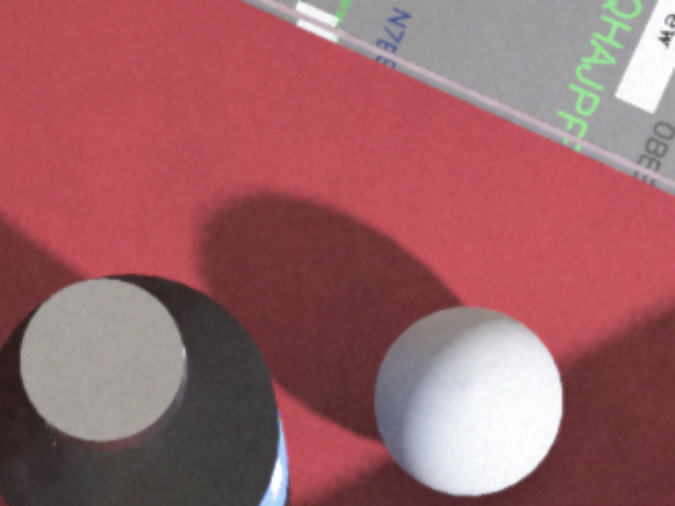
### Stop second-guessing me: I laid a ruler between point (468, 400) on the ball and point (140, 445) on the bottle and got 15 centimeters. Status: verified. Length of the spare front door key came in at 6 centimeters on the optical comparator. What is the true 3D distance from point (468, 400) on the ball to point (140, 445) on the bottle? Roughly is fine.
15 centimeters

